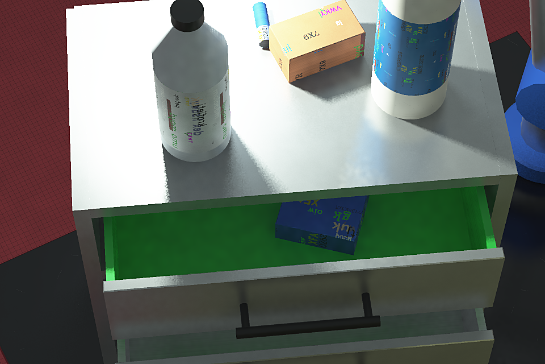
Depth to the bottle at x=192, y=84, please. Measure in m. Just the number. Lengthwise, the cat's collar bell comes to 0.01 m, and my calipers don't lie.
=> 1.38
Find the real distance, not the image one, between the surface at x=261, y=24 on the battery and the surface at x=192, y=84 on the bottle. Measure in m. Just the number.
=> 0.21
